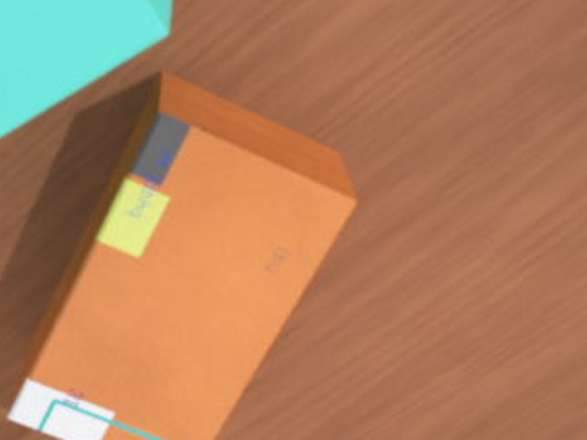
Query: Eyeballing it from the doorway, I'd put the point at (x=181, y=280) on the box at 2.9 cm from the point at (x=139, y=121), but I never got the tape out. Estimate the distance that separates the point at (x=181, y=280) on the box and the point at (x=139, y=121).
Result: 4 cm.
